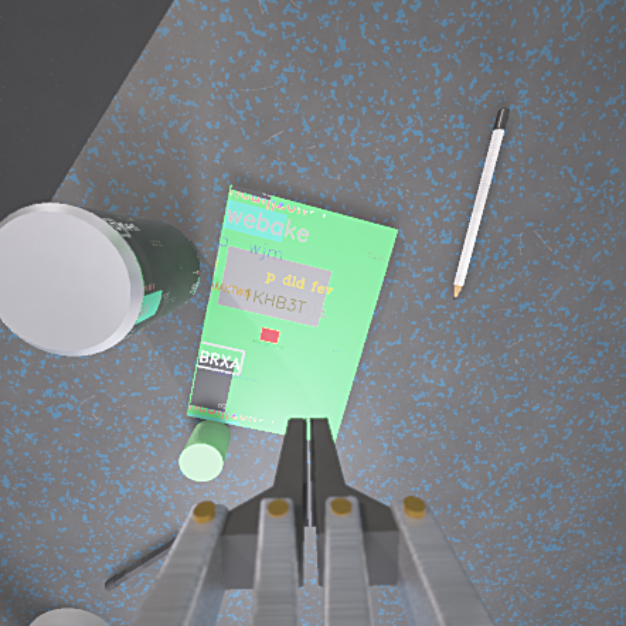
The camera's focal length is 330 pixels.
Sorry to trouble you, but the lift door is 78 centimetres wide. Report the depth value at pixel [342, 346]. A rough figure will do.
around 27 centimetres
